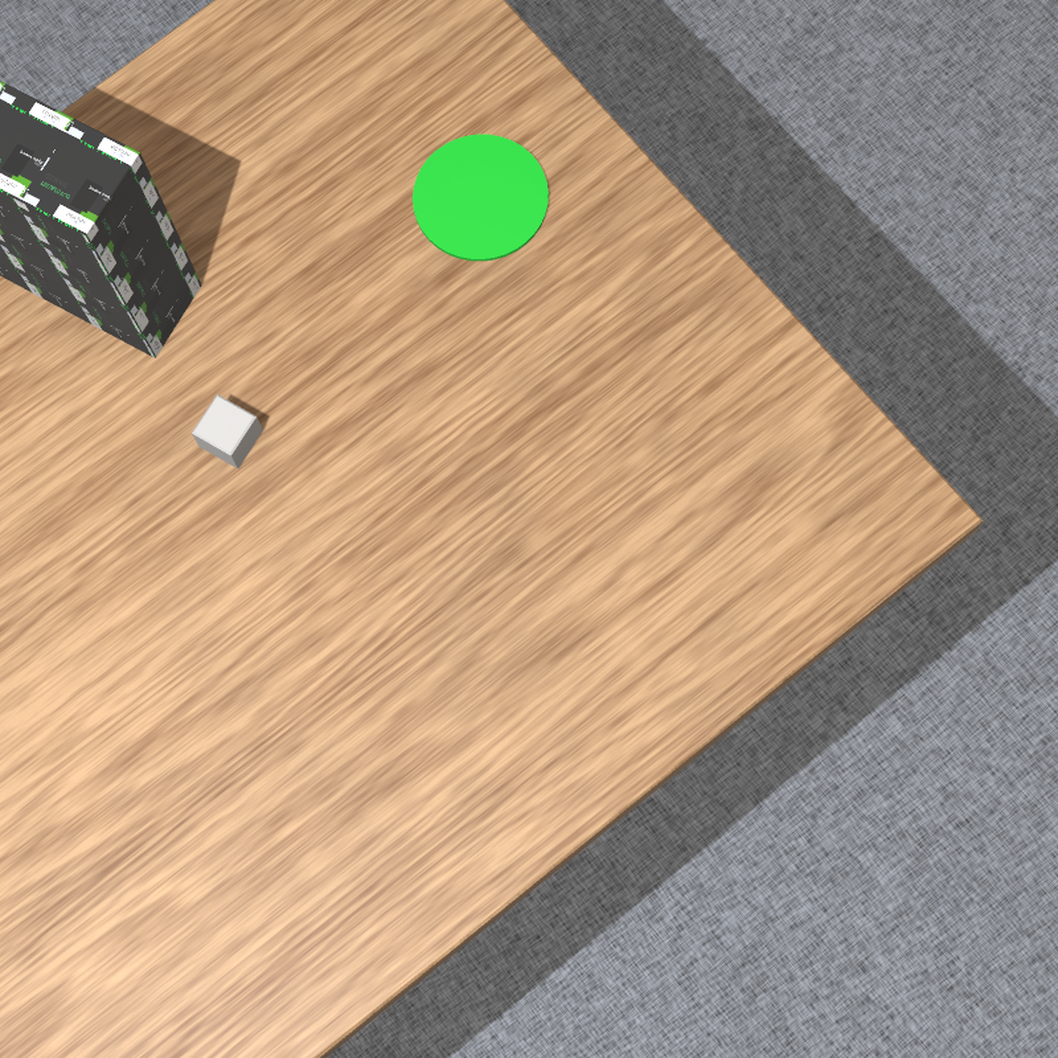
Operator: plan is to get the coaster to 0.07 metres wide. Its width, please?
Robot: The coaster: about 0.1 metres.
